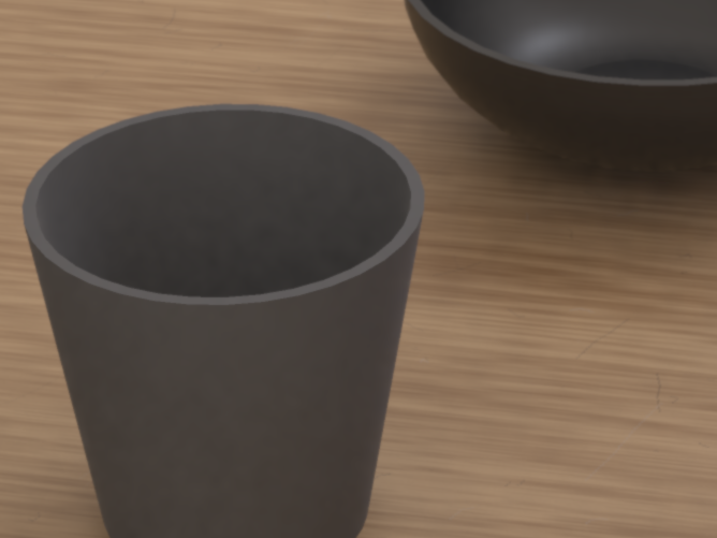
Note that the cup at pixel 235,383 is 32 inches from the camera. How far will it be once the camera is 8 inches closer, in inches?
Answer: 24
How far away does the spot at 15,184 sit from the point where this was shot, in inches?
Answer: 41.1
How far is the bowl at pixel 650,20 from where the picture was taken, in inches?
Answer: 43.8
